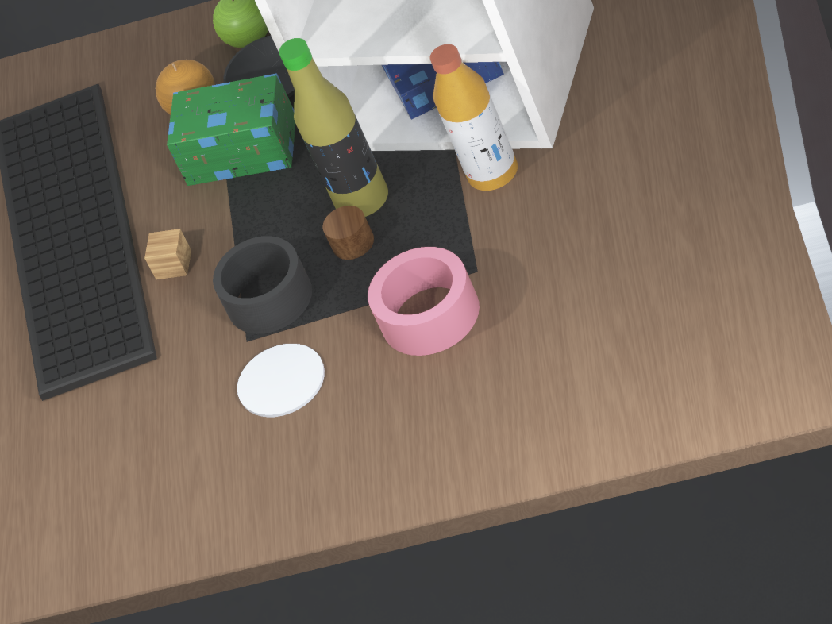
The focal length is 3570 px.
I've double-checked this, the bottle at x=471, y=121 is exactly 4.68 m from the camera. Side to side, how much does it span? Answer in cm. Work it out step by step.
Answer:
Depth ≈ 468.0 cm, as given
Edge pixels: (445, 126), (494, 106)
Size in pixels = √((494 - 445)² + (126 - 106)²) = 53 px
Actual size = depth × size in pixels / focal length = 468.0 × 53 / 3570 = 6.9 cm
